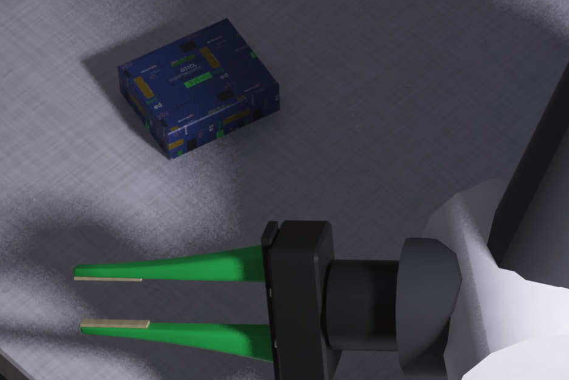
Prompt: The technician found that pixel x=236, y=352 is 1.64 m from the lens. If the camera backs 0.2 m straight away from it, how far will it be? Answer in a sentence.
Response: That comes to 1.84 m.

